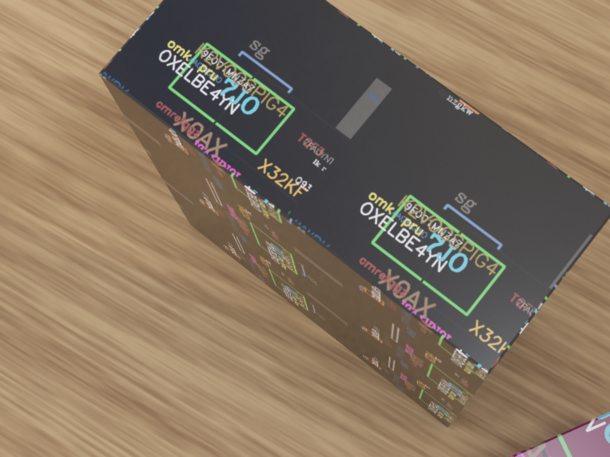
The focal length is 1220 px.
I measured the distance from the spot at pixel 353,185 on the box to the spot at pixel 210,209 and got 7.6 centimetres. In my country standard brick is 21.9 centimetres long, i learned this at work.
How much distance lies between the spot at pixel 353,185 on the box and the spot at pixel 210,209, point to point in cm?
7.6 centimetres.

